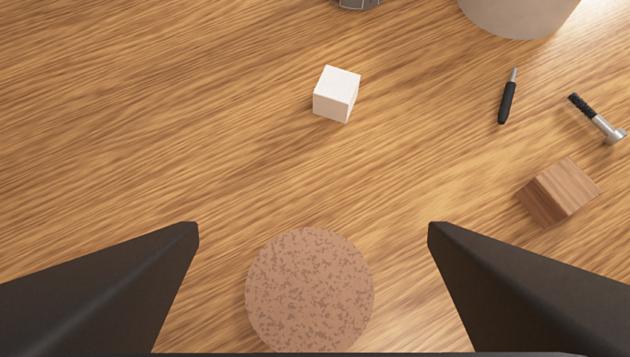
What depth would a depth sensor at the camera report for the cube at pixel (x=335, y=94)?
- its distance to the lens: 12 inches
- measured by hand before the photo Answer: 12 inches
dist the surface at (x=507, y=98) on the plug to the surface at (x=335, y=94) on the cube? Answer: 5.6 inches
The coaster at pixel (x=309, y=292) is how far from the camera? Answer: 10.7 inches
